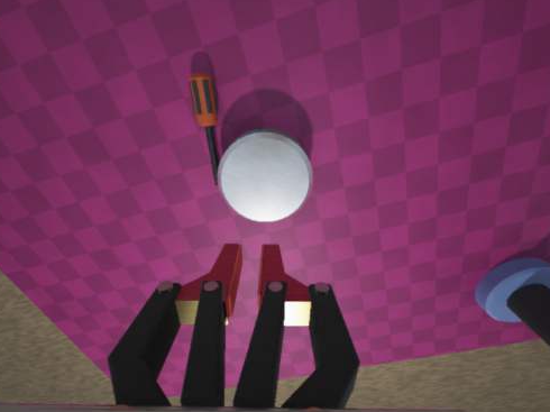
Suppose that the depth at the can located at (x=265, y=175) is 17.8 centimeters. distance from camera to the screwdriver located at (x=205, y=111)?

about 17.2 centimeters

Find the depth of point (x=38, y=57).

about 17 centimeters

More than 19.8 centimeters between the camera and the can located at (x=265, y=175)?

no

